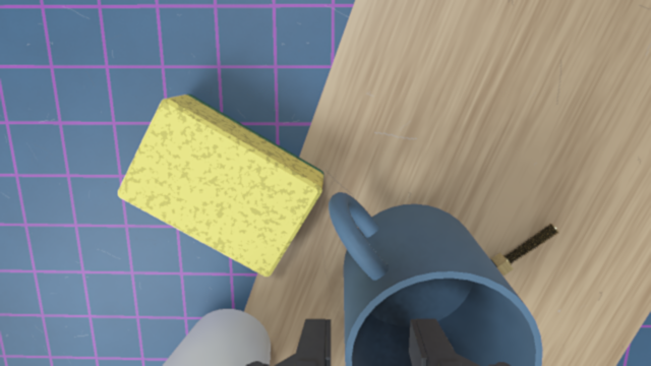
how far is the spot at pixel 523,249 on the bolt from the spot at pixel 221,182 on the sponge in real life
187 mm
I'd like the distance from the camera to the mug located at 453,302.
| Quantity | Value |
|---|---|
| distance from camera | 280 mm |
280 mm
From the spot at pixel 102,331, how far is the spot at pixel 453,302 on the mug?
232 mm
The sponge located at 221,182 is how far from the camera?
229 mm
